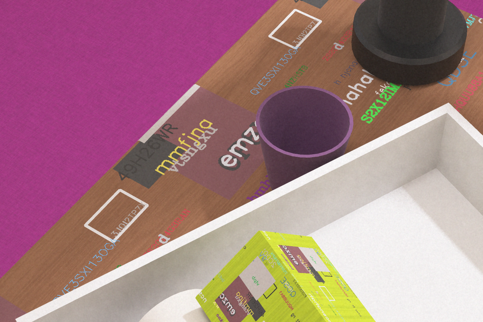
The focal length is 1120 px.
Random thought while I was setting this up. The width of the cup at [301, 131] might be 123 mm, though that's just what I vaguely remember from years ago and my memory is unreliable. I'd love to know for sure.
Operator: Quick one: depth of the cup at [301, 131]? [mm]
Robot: The distance between the lens and the cup at [301, 131] is 985 mm.
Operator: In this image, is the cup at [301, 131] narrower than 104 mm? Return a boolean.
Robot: True
